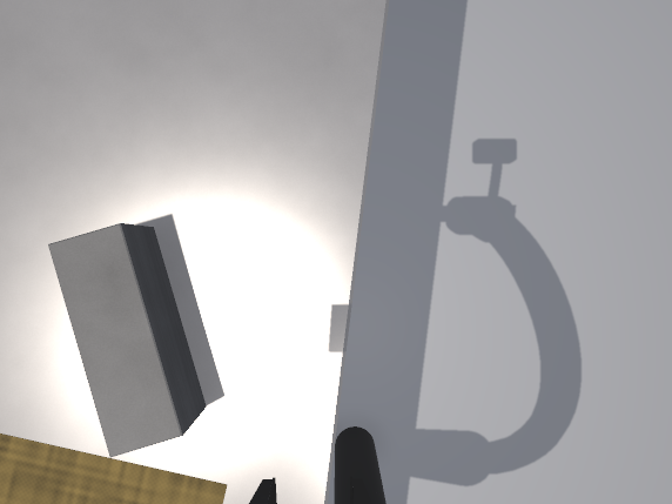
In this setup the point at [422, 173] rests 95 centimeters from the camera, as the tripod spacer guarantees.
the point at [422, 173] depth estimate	95 centimeters
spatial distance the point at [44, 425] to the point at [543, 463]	96.5 centimeters
